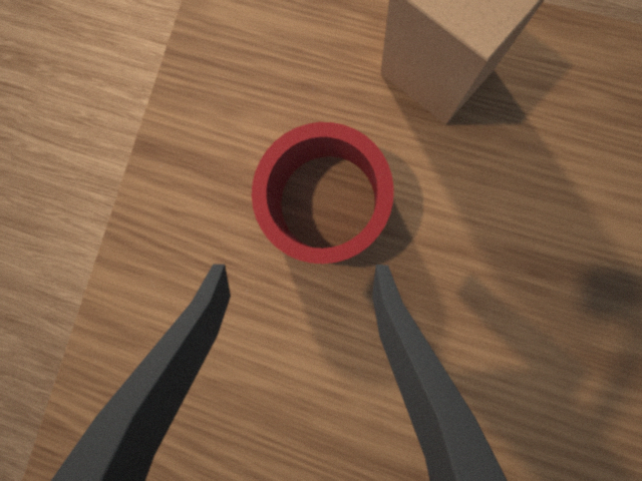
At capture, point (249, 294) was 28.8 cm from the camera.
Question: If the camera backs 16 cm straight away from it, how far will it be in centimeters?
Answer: 44.8 cm

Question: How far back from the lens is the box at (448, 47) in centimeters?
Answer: 20 cm

